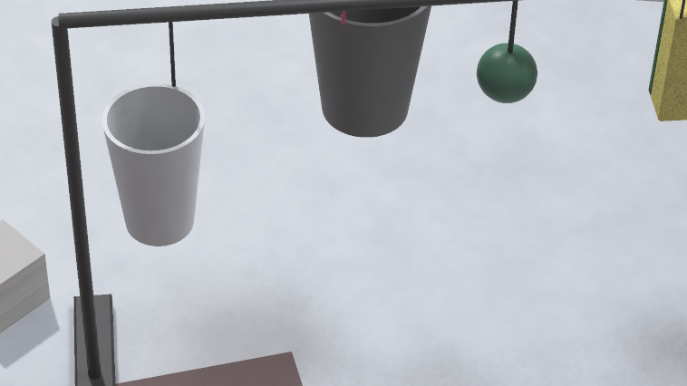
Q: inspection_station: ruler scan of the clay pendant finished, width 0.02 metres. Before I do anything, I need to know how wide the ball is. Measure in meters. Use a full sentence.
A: The ball has a width of 0.04 metres.
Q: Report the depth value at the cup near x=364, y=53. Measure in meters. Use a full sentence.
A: The depth of the cup near x=364, y=53 is 1.21 metres.
